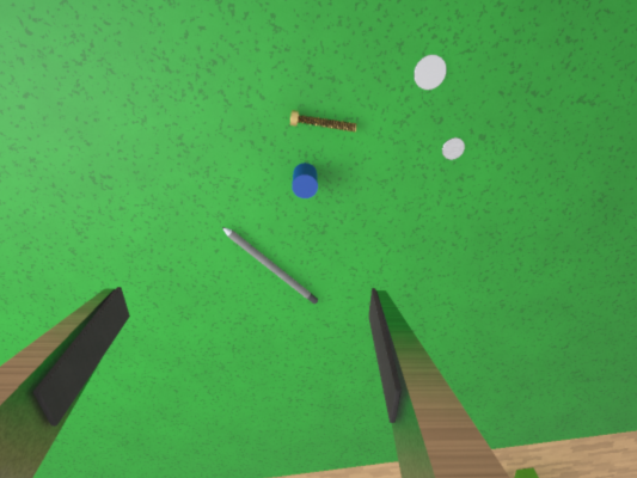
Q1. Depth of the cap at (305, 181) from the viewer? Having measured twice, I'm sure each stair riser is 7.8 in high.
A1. approximately 11.9 in

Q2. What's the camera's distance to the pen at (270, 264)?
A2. approximately 14.7 in

